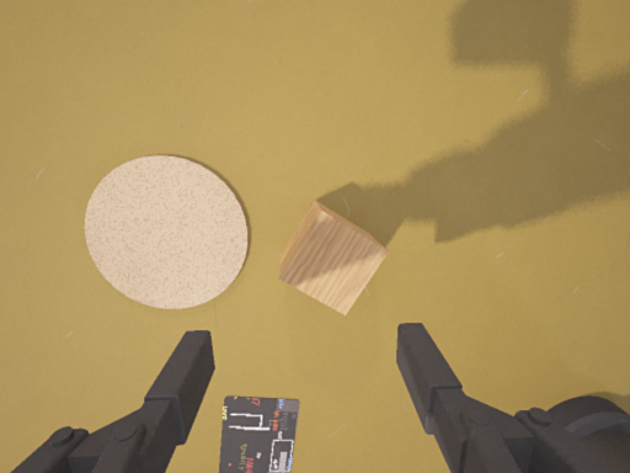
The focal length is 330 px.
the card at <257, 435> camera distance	242 mm
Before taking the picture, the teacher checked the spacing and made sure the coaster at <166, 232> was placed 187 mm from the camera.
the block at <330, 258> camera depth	161 mm
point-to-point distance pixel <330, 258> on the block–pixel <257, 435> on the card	151 mm
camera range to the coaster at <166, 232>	187 mm
